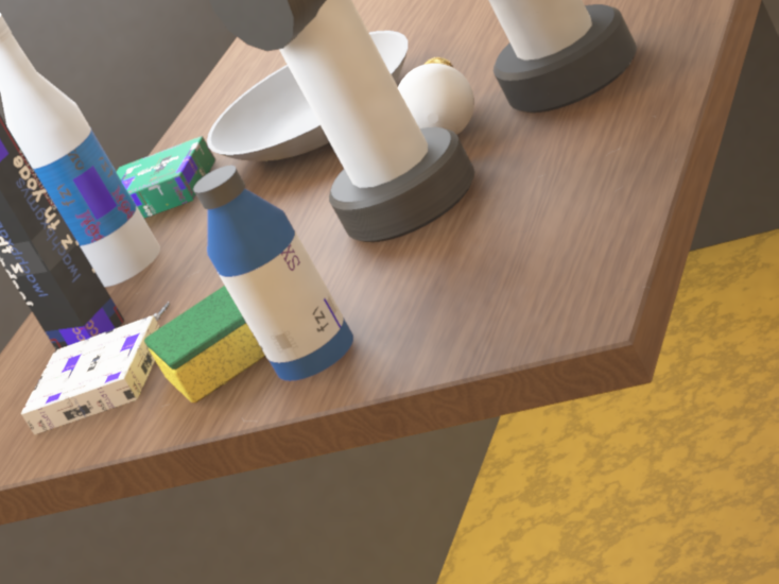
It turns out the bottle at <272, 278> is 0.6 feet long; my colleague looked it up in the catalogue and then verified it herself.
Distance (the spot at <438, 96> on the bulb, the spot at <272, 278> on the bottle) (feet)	1.2
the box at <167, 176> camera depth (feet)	6.7
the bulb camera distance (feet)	5.9
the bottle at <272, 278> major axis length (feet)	0.6
